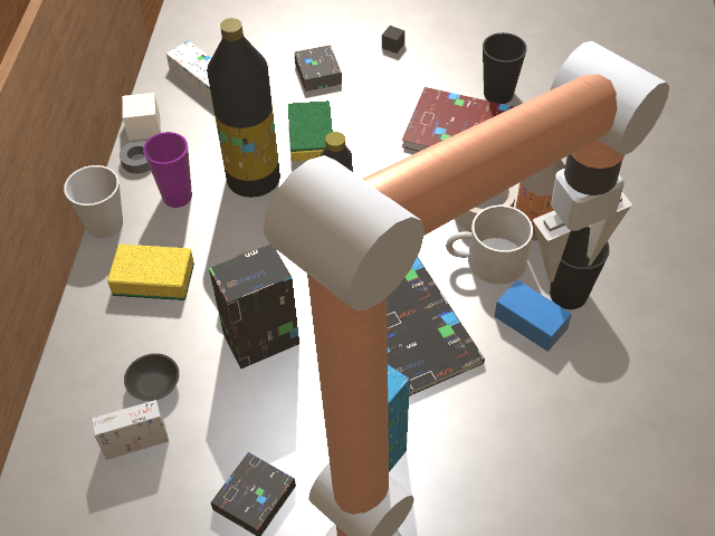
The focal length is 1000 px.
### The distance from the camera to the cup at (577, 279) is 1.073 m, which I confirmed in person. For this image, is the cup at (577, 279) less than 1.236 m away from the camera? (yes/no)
Yes

